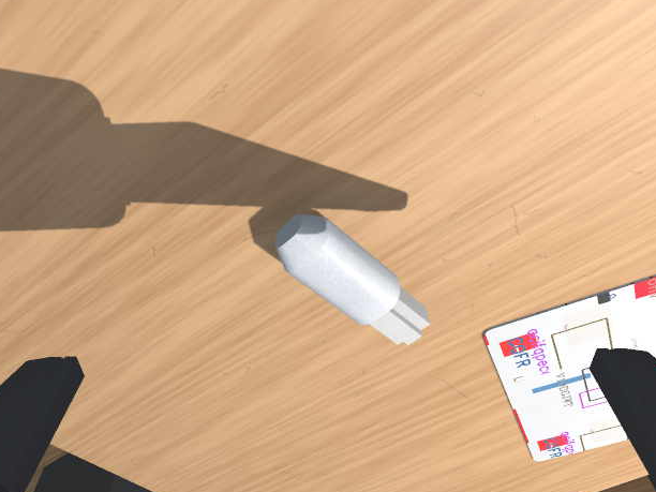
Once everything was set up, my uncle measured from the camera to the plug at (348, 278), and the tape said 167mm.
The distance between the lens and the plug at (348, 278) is 167mm.
